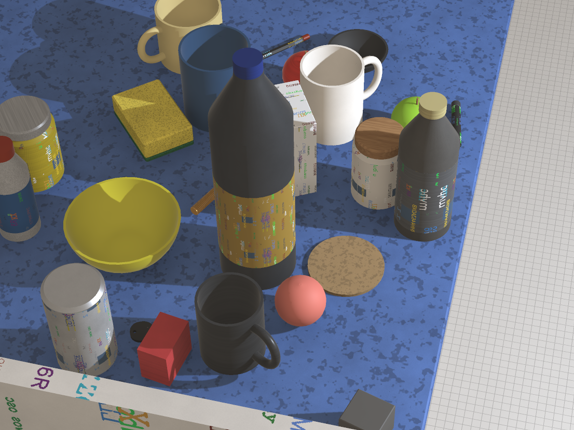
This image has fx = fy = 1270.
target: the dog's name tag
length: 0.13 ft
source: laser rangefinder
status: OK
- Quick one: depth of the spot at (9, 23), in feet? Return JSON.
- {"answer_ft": 5.8}
